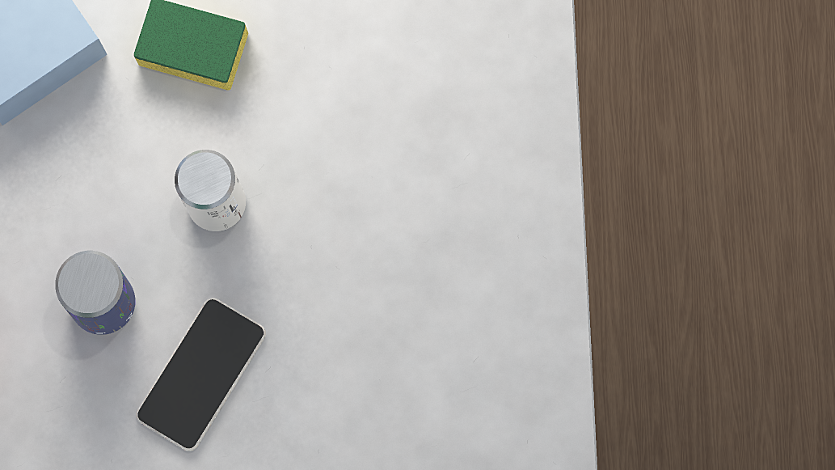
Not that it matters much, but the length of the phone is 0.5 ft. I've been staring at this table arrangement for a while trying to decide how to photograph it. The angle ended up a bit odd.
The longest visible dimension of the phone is 0.5 ft.
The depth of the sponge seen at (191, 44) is 12.1 ft.
